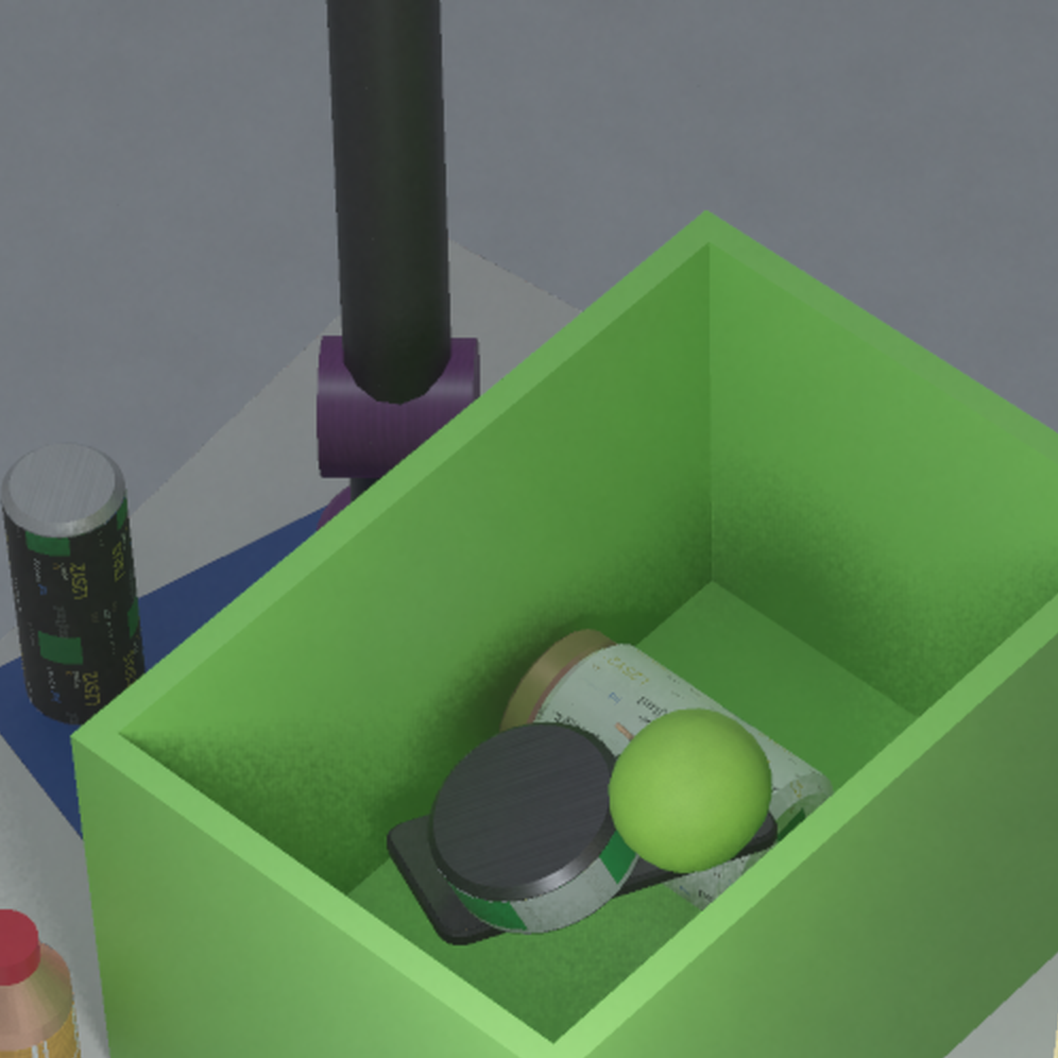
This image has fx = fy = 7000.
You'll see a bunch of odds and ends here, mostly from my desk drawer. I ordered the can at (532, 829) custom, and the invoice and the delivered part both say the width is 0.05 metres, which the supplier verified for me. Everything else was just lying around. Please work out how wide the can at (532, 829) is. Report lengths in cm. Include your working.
Physical span ≈ 5.0 cm, as given
So the width is 5.0 cm.
